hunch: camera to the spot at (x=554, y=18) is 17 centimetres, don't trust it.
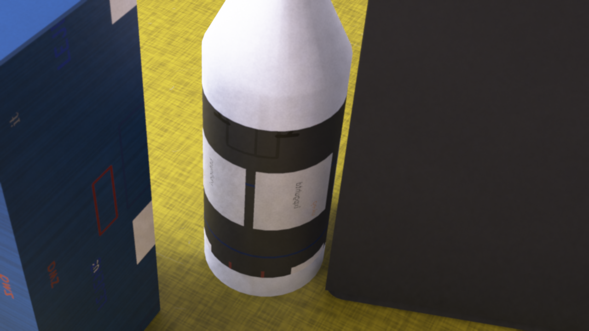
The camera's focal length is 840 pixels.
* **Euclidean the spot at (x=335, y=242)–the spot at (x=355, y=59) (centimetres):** 21.2
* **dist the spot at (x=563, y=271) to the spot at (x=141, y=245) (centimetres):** 18
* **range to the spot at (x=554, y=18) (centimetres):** 24.7
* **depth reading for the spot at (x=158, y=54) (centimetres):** 54.4
